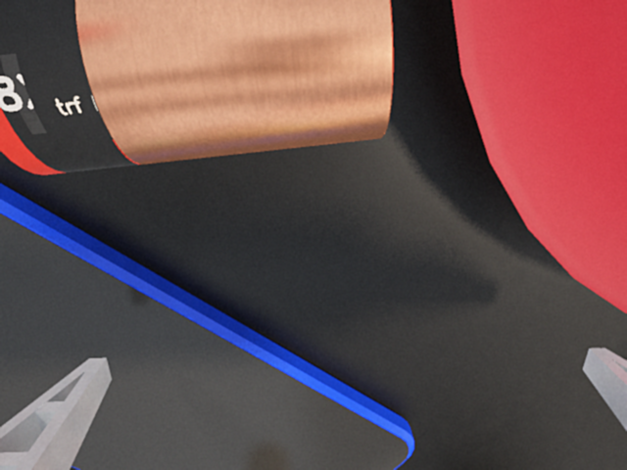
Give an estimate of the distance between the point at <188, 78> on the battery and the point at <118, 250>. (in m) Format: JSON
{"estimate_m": 0.063}

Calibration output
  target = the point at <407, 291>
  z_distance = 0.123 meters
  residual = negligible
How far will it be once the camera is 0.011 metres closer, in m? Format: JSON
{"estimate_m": 0.112}

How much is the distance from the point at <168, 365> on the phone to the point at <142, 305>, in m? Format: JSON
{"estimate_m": 0.02}

